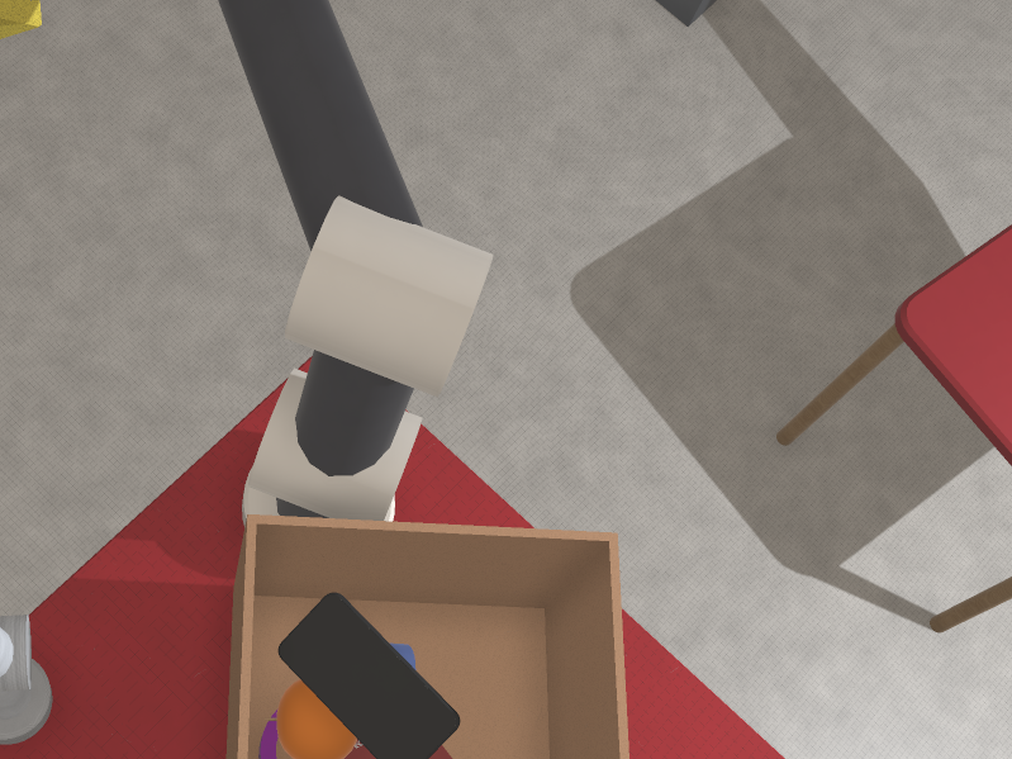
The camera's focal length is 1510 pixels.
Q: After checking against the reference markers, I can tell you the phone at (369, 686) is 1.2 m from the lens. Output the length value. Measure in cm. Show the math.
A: Distance = 120.0 cm (your figure)
Edges: (302, 619), (434, 753)
Apparent span = sqrt((434 - 302)^2 + (753 - 619)^2) = 188 px
Actual span = distance * apparent span / focal length = 120.0 * 188 / 1510 = 14.9 cm
